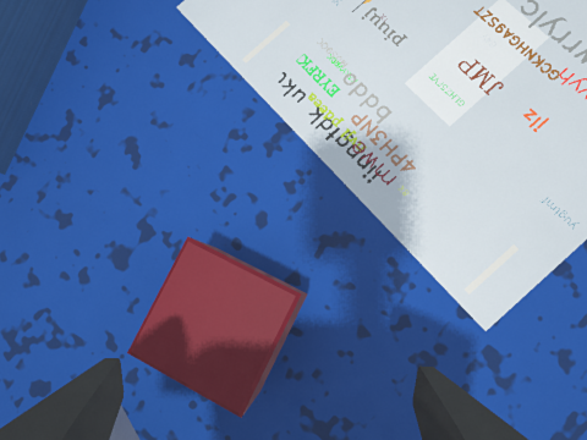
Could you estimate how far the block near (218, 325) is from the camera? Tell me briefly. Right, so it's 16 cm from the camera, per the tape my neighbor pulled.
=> You said it's 16 cm.
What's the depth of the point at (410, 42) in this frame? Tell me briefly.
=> It's 22 cm away.
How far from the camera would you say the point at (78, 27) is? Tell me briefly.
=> Depth: 23.6 cm.
